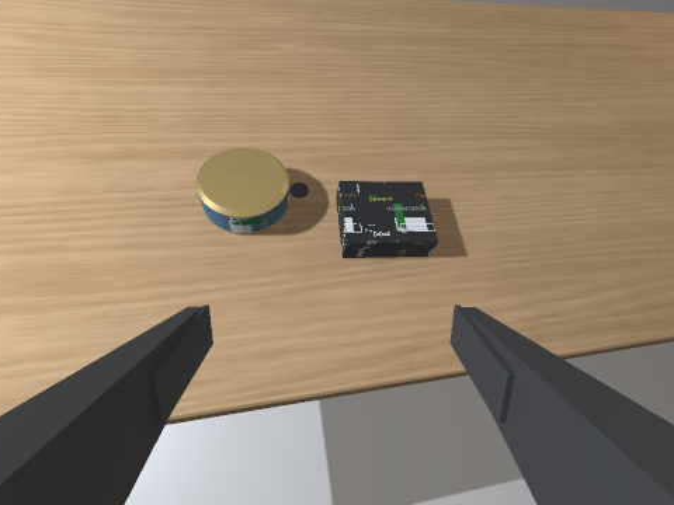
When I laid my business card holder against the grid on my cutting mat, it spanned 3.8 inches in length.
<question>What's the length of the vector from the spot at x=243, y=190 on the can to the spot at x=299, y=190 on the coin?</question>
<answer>From the spot at x=243, y=190 on the can to the spot at x=299, y=190 on the coin it is 2.7 inches.</answer>
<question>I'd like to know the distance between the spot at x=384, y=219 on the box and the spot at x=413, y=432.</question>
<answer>Between the spot at x=384, y=219 on the box and the spot at x=413, y=432, the distance is 27 inches.</answer>
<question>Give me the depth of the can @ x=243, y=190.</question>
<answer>The can @ x=243, y=190 sits 12.5 inches from the camera.</answer>
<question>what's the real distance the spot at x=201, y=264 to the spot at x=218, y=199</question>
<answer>Straight-line distance, the spot at x=201, y=264 to the spot at x=218, y=199: 2.4 inches.</answer>
